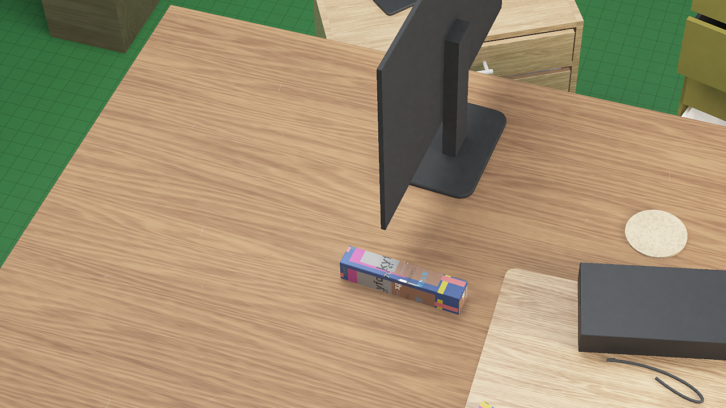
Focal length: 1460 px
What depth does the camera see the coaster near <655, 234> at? approx. 243 centimeters
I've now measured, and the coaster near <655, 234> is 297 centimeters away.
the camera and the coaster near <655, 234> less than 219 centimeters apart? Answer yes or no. no
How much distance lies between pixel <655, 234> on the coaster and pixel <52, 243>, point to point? approx. 124 centimeters
